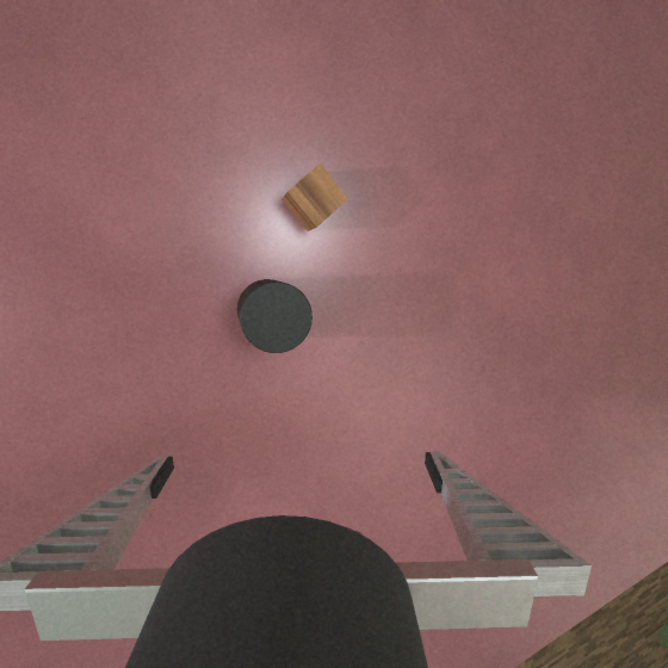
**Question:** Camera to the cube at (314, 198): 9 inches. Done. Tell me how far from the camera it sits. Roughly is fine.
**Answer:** 9 inches

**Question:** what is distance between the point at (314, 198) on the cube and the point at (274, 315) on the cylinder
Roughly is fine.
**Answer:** 3 inches

